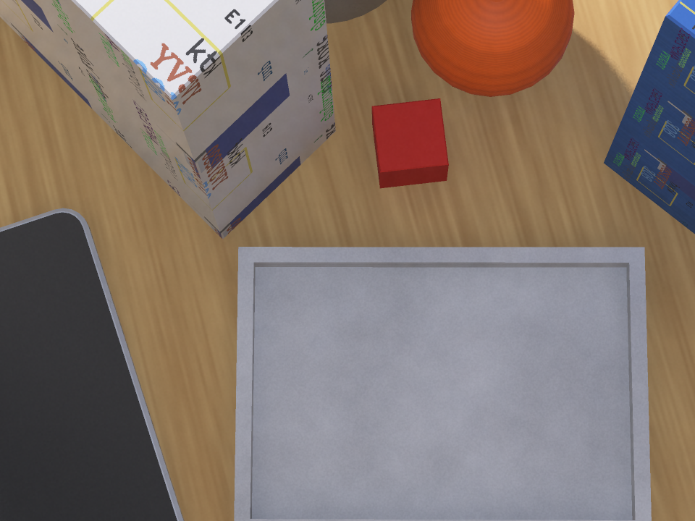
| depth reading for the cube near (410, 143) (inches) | 29.8 |
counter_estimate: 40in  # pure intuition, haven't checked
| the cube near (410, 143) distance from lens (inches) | 29.8 |
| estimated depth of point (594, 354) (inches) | 30 |
